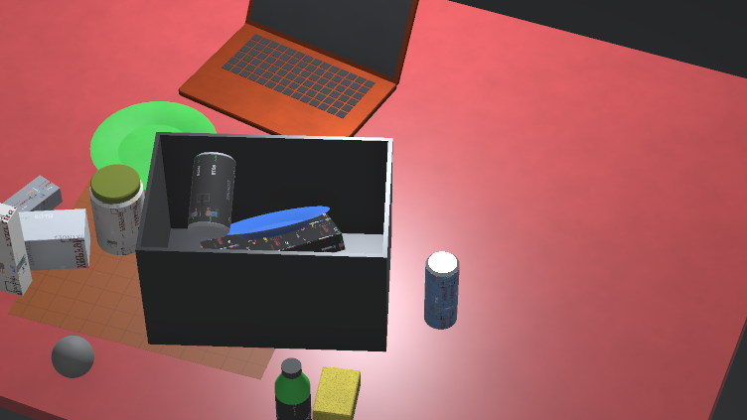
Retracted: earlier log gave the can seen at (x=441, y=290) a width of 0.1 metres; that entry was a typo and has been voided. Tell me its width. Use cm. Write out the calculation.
Distance from the camera ~ 286.3 cm
Edges: (425, 289), (457, 291)
Size in pixels = sqrt((457 - 425)**2 + (291 - 289)**2) = 32 px
Focal length ~ 1830 px
Real size = distance from the camera * size in pixels / focal length = 286.3 * 32 / 1830 = 5.0 cm
